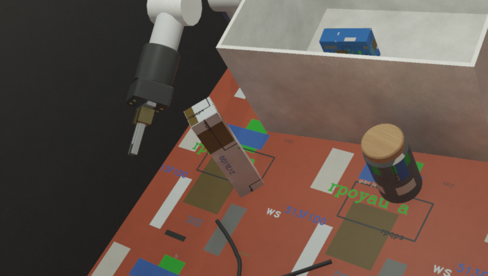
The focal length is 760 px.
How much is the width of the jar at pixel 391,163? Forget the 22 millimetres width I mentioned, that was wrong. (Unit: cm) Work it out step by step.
Distance from the camera ~ 107.9 cm
Edge pixels: (370, 172), (413, 155)
Apparent span = sqrt((413 - 370)**2 + (172 - 155)**2) = 46 px
Actual span = distance from the camera * apparent span / focal length = 107.9 * 46 / 760 = 6.5 cm
